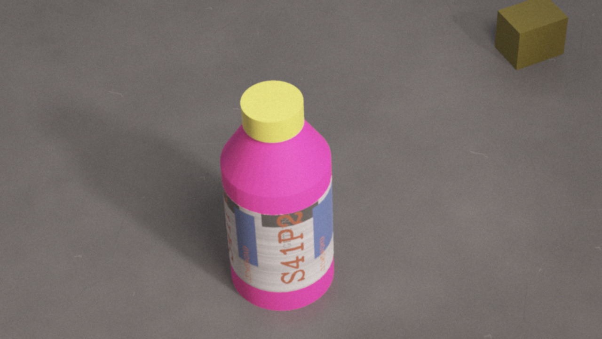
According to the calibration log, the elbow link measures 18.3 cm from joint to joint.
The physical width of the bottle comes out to 5.4 cm.
